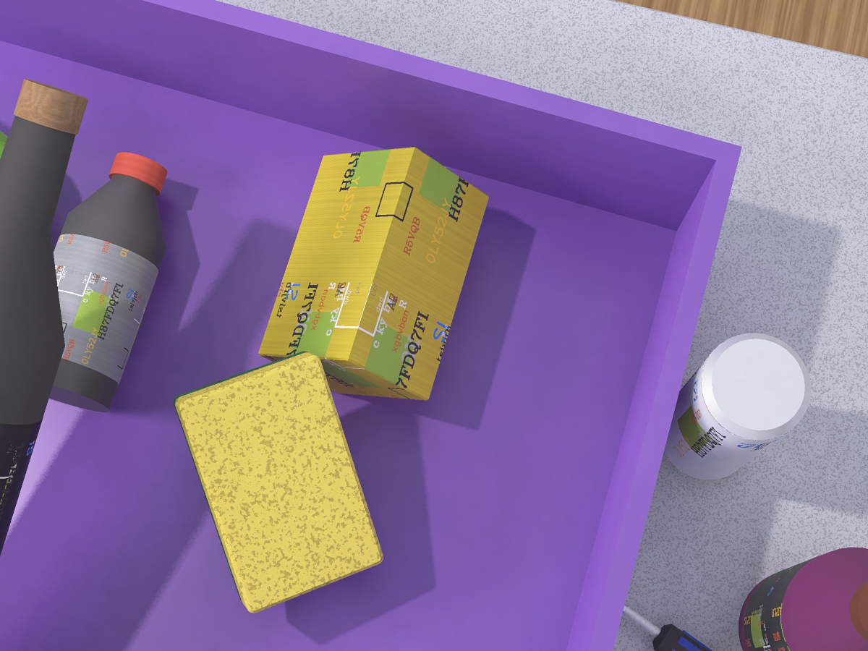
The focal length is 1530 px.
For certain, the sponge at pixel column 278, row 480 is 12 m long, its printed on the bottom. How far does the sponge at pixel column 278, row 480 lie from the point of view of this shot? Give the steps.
12 m can't be right, so I'll go by the picture.
True size ≈ 11.7 cm
Edges: (243, 372), (317, 588)
Size in the image = √((317 - 243)² + (588 - 372)²) = 228 px
Depth = focal length · true size / size in the image = 1530 · 11.7 / 228 = 78.5 cm
